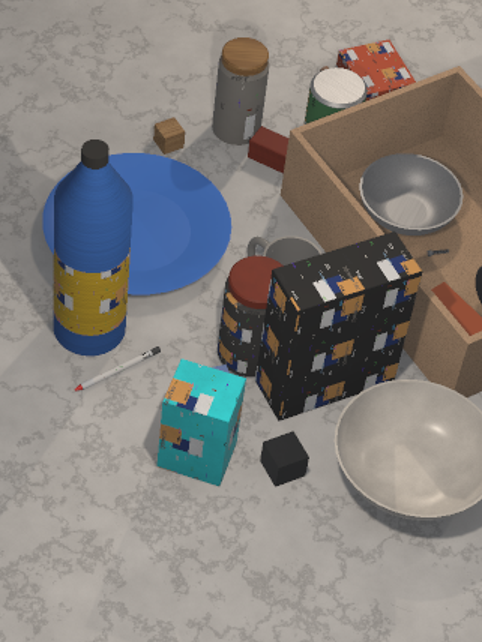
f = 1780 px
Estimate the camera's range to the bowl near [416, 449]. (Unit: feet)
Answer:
Around 6.8 ft
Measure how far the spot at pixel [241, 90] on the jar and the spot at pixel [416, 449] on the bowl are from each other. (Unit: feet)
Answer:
Around 1.7 ft
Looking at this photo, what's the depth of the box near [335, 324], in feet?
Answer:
Around 6.5 ft
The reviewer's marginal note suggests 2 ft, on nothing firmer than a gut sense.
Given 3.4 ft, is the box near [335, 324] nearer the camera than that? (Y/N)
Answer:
N
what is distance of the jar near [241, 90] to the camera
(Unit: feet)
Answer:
Around 7.5 ft
